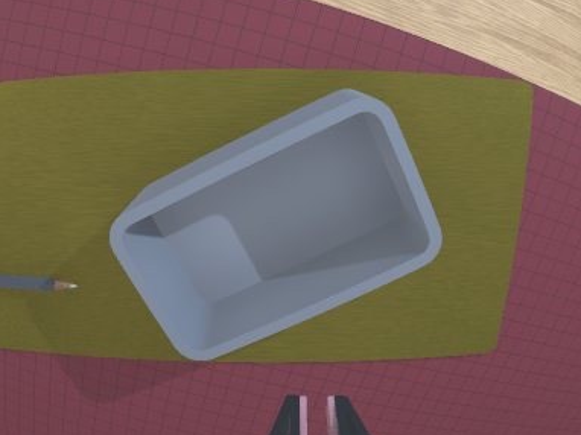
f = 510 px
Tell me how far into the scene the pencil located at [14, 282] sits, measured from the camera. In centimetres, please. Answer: about 32.7 cm
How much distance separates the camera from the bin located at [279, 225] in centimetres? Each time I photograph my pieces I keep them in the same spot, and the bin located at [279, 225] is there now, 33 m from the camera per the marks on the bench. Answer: Roughly 32.7 cm. The 33 m figure must have the wrong number or unit.
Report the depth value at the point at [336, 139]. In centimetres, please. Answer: about 31.1 cm
